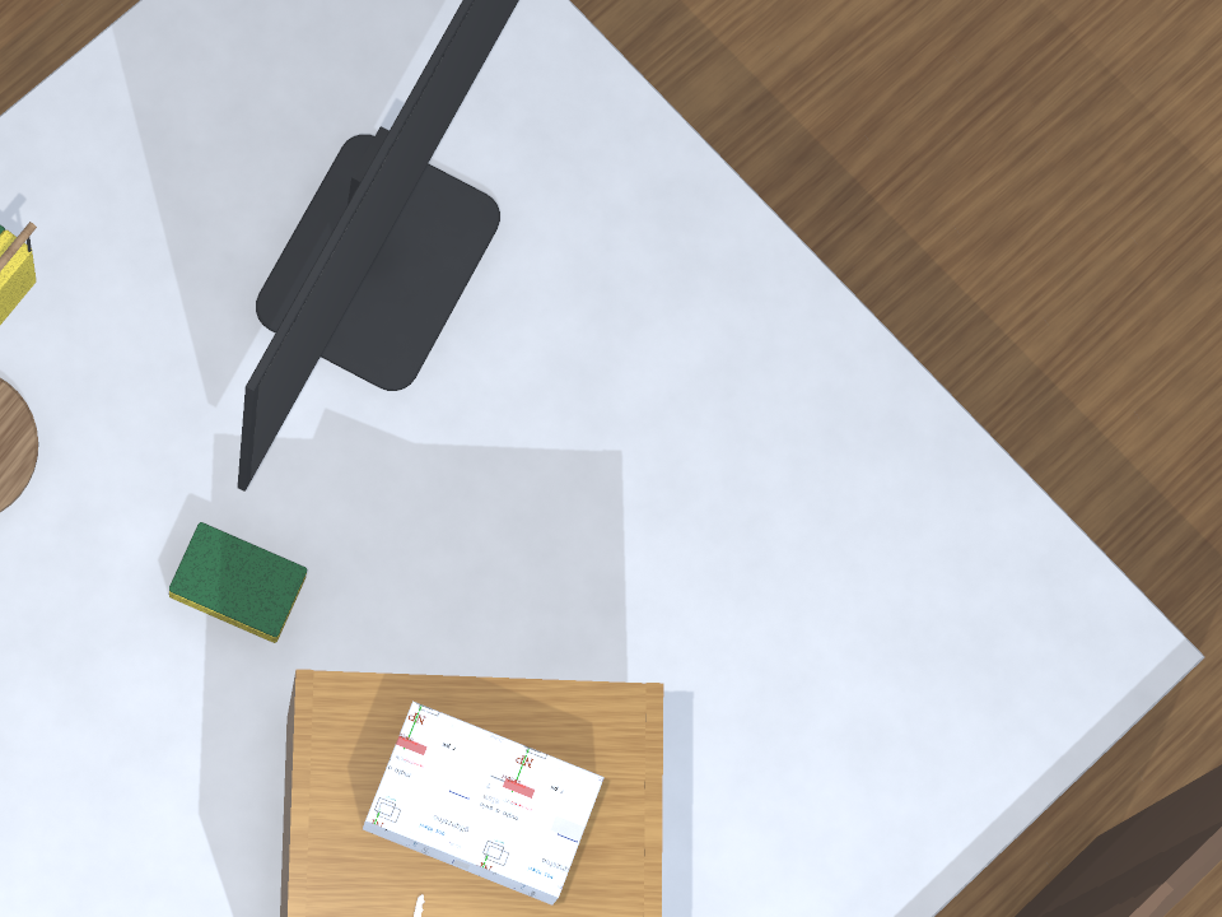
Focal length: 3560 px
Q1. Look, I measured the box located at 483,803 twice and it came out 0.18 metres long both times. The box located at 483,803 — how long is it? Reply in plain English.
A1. 0.18 metres, going by the figure you gave.

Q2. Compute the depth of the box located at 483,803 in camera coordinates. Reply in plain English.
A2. The depth is 3.11 metres.

